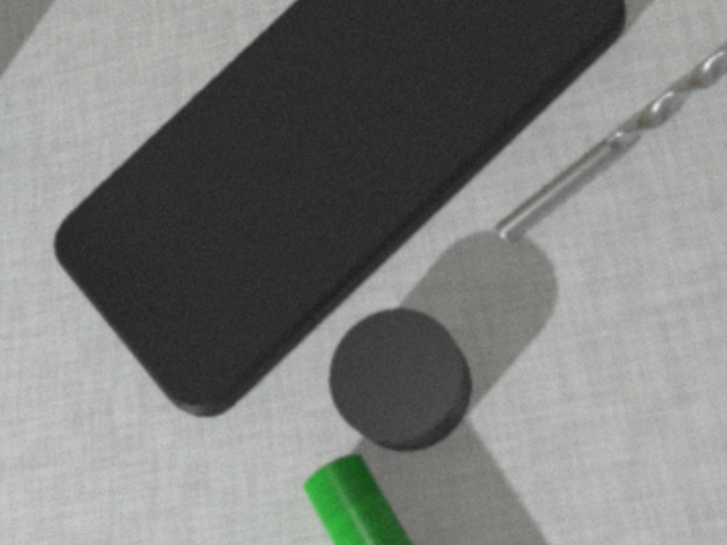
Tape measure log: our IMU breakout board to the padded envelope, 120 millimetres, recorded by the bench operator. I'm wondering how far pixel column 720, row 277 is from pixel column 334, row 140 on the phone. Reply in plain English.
The distance from pixel column 334, row 140 on the phone to pixel column 720, row 277 is 93 millimetres.

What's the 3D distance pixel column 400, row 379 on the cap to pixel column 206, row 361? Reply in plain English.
The Euclidean distance from pixel column 400, row 379 on the cap to pixel column 206, row 361 measures 48 millimetres.

